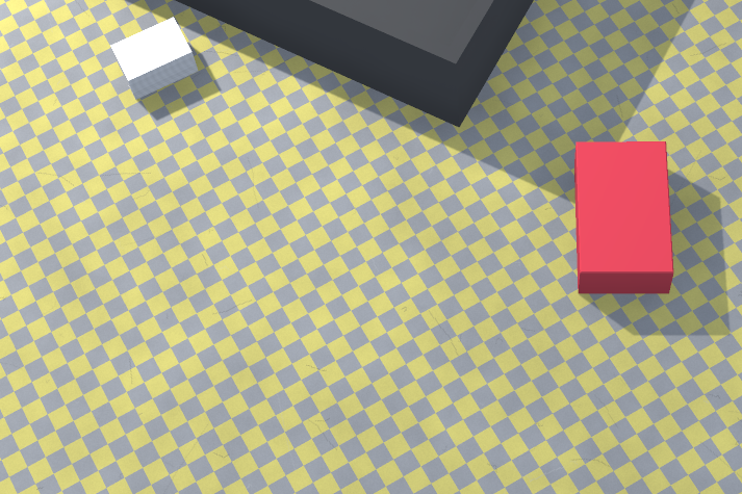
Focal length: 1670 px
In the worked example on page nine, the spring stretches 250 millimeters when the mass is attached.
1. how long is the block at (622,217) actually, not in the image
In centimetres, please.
about 8.5 centimetres
